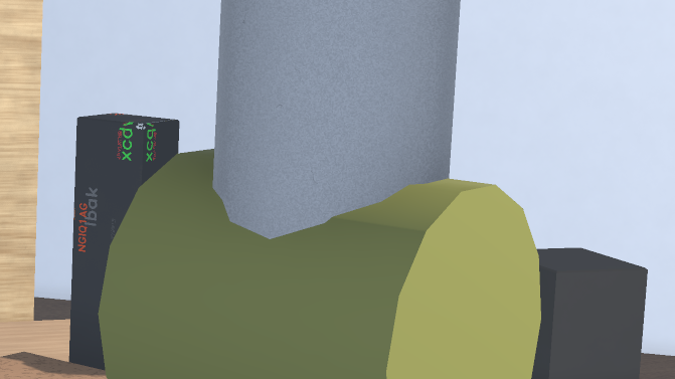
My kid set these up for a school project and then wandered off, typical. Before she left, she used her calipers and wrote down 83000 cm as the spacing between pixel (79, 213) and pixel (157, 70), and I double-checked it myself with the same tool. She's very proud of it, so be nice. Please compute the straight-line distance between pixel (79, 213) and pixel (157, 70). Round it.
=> 83000 cm can't be right. It looks like about 358 cm.
